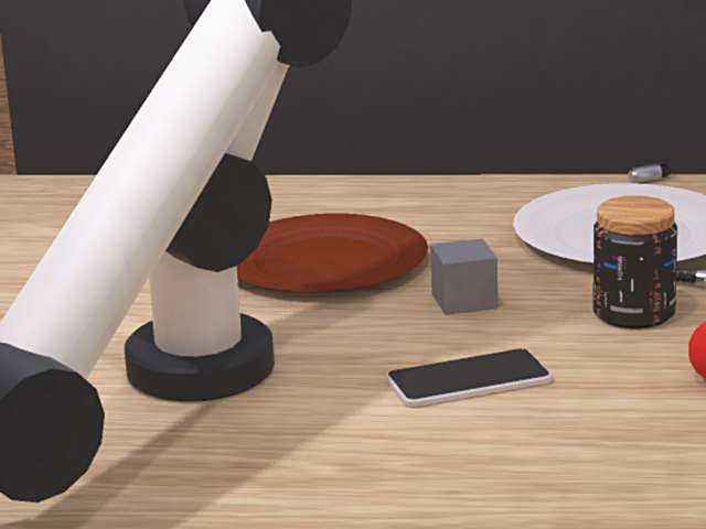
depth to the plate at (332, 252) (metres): 2.12
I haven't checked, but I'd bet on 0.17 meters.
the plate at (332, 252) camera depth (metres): 2.12
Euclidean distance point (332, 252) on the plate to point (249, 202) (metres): 0.36
